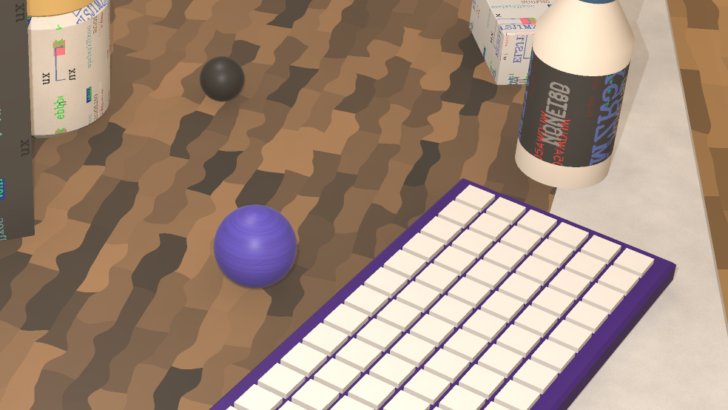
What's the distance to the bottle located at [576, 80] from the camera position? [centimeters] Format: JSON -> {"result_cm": 94.2}
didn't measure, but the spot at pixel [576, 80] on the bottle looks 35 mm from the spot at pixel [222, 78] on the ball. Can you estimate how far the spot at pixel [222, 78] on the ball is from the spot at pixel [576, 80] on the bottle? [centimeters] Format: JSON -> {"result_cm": 21.2}
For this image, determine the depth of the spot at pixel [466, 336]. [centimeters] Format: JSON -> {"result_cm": 83.8}
